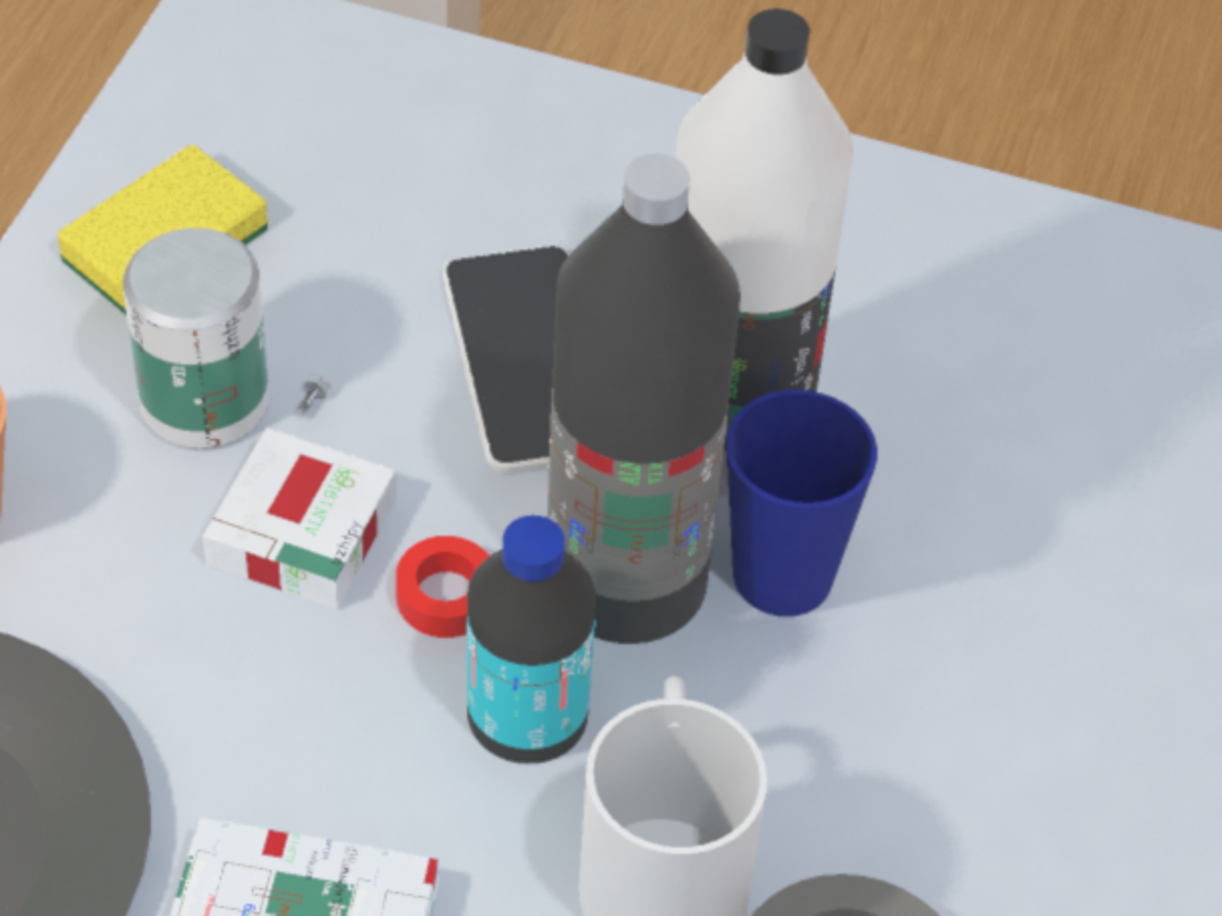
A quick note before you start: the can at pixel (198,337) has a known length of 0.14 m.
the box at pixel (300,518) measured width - 0.09 m
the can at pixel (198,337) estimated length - 0.14 m
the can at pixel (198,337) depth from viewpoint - 1.65 m
